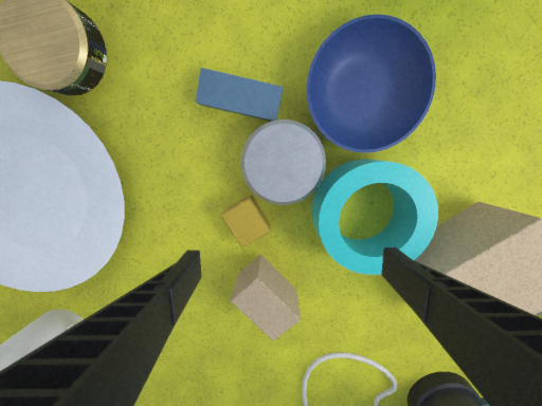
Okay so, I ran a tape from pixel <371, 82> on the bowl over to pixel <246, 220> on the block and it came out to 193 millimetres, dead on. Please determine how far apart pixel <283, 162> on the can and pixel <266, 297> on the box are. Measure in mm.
138

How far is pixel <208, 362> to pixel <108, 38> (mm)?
406

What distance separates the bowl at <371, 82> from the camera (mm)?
250

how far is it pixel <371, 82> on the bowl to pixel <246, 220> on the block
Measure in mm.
193

